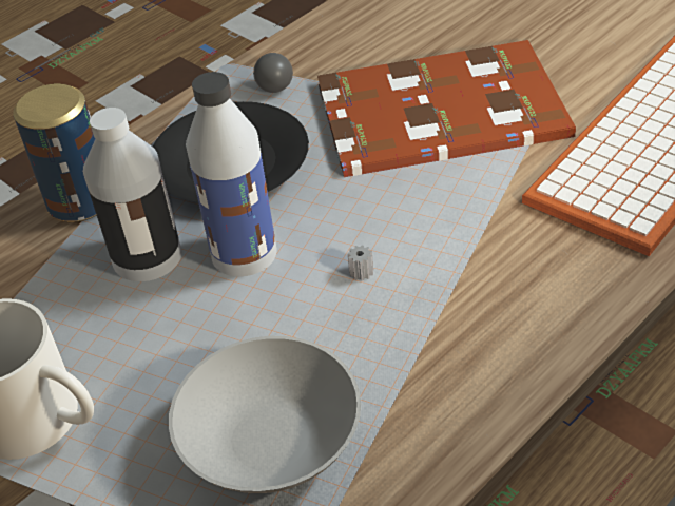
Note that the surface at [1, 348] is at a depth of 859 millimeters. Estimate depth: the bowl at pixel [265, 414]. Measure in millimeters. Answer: 835 millimeters
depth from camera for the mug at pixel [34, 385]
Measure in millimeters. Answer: 792 millimeters
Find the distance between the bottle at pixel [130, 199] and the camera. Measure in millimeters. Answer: 891 millimeters
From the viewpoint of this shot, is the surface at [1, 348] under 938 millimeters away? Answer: Yes
